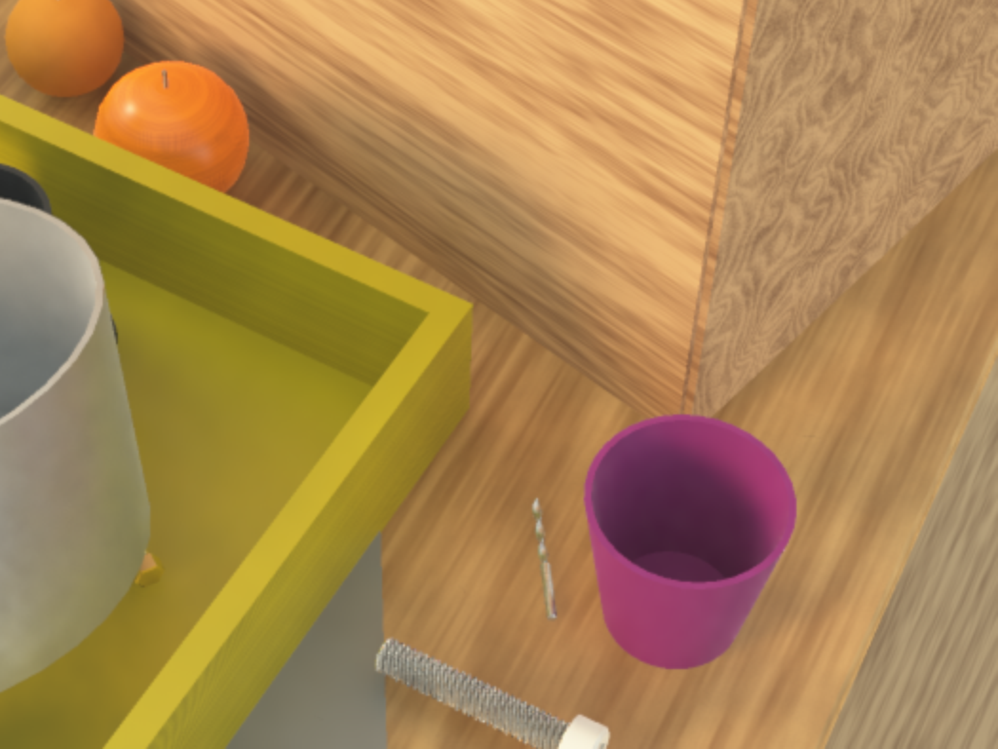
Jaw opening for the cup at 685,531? About 81 millimeters
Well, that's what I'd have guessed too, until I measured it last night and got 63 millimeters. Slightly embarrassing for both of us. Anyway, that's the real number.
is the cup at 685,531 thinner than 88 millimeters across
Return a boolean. True
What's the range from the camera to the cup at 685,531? About 752 millimeters
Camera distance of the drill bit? About 756 millimeters
